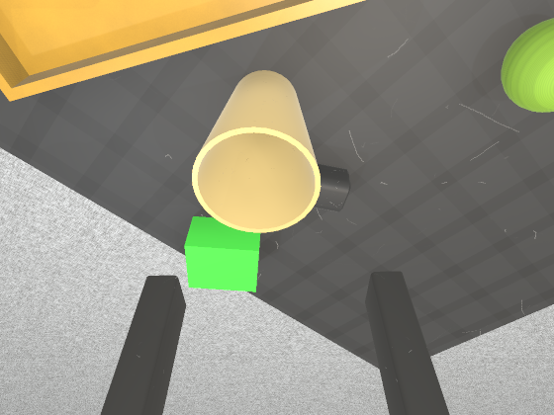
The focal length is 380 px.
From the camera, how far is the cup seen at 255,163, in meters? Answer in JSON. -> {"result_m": 0.275}
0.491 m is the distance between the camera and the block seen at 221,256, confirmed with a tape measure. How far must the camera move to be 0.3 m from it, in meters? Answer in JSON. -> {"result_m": 0.191}
